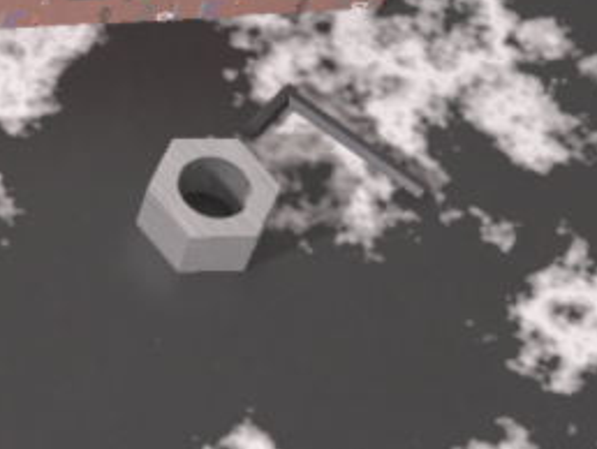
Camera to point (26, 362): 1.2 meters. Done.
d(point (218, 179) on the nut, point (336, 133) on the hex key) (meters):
0.04
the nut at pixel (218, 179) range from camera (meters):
1.24
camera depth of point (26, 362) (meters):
1.2
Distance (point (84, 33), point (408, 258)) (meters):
0.11
